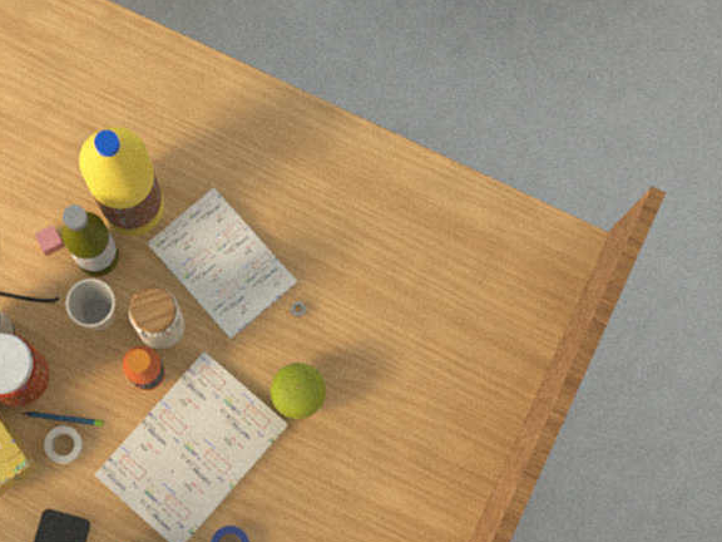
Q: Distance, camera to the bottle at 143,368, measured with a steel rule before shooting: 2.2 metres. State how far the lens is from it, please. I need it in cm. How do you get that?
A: Distance = 220.0 cm (from the question)
So the depth is 220.0 cm.
